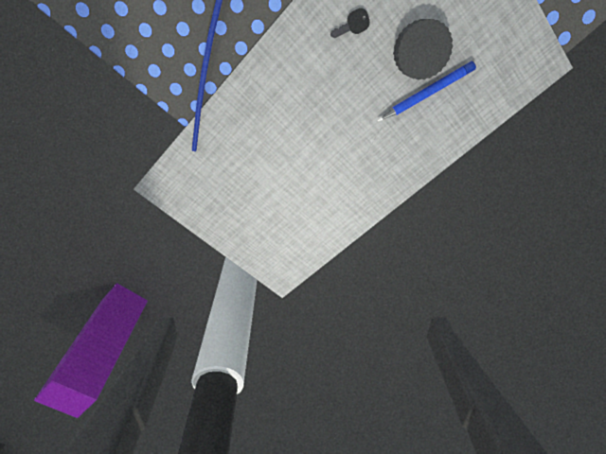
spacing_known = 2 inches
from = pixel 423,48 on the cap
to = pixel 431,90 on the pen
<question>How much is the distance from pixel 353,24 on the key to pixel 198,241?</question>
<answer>58.5 inches</answer>
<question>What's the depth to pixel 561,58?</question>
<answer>16.6 inches</answer>
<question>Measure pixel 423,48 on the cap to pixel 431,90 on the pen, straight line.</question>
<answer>2 inches</answer>
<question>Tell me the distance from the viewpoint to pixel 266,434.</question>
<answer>102.1 inches</answer>
